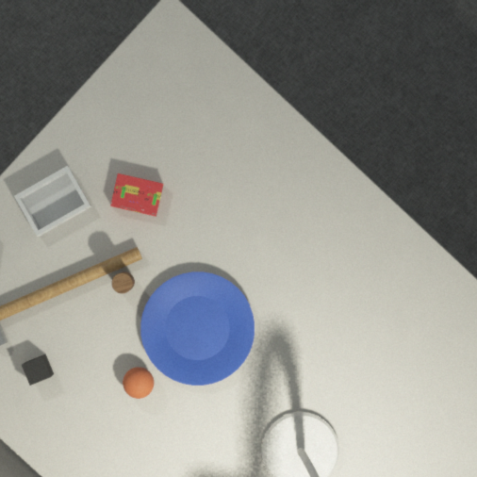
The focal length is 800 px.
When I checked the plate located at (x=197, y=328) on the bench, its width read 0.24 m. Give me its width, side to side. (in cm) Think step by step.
Actual size ~ 24.0 cm (from the question)
No estimate is needed, so the answer is 24.0 cm.
